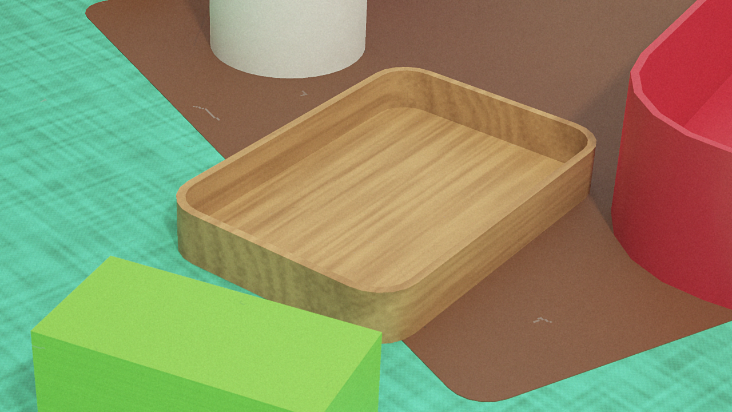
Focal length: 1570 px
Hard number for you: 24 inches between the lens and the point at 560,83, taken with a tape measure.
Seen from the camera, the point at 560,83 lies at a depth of 24 inches.
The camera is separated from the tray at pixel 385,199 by 20.6 inches.
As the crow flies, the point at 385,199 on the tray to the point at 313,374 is 6.2 inches.
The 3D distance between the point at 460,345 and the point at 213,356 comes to 4.1 inches.
